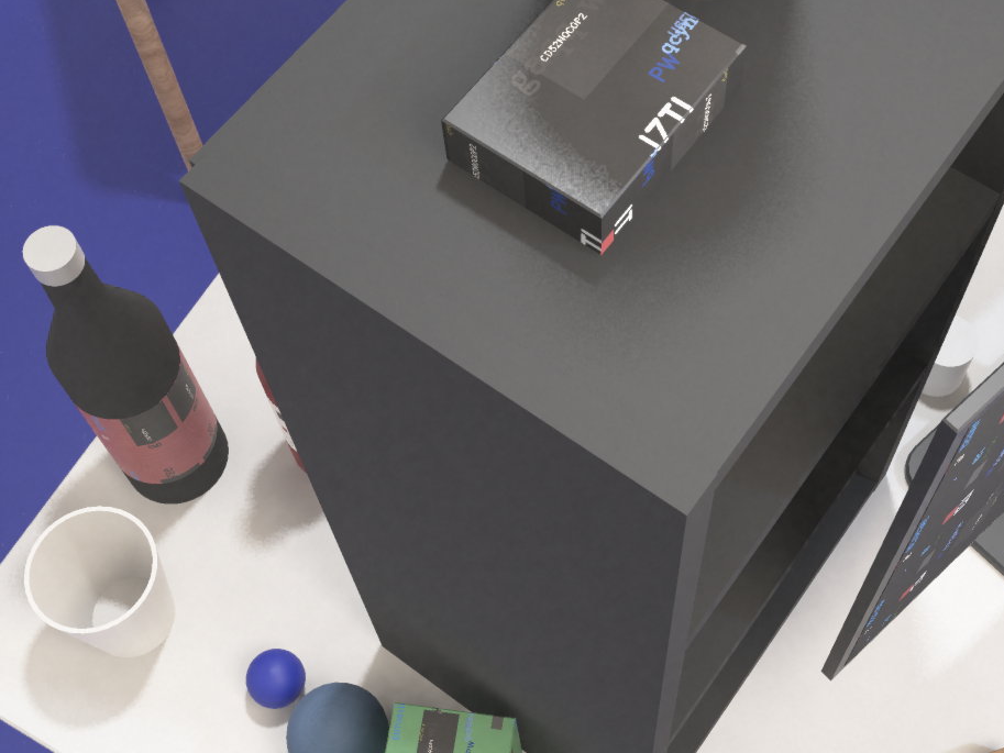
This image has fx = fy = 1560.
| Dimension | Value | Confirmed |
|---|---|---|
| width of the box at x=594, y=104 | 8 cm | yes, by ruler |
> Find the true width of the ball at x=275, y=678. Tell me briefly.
Measured across, the ball at x=275, y=678 comes to 3.4 cm.
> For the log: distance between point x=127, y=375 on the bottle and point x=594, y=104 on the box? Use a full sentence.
The 3D distance between point x=127, y=375 on the bottle and point x=594, y=104 on the box comes to 45.6 cm.
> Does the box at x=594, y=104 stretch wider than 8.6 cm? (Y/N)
N.
